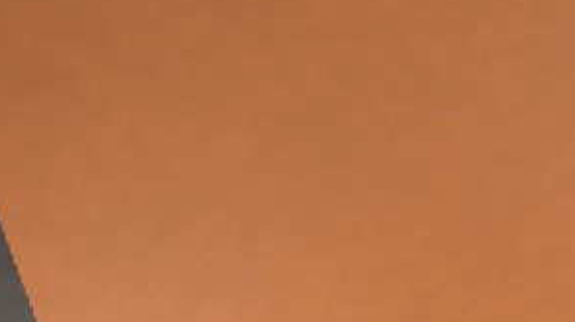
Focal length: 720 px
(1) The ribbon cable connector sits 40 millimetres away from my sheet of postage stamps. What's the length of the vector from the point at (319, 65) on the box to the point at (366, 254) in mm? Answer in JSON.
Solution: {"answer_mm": 65}
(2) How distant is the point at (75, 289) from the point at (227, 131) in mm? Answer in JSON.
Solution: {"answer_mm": 76}
